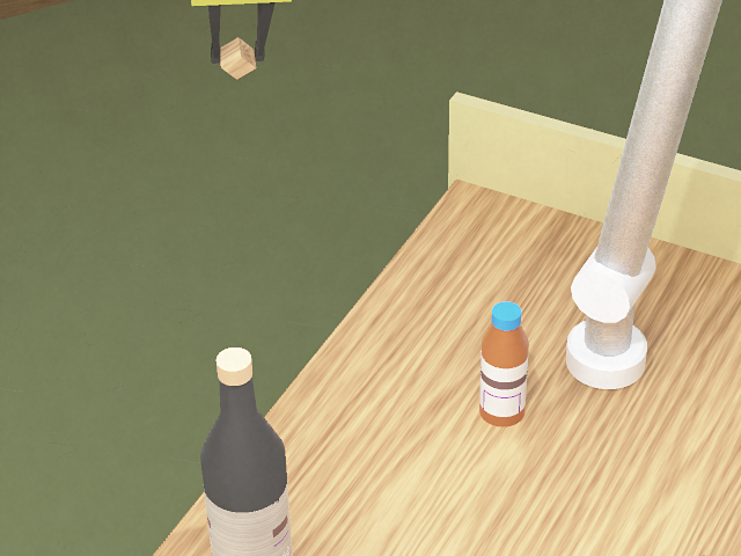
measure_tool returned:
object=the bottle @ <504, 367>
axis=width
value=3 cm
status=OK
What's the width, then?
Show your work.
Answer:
True span ≈ 3.0 cm (as stated)
So the width is 3.0 cm.
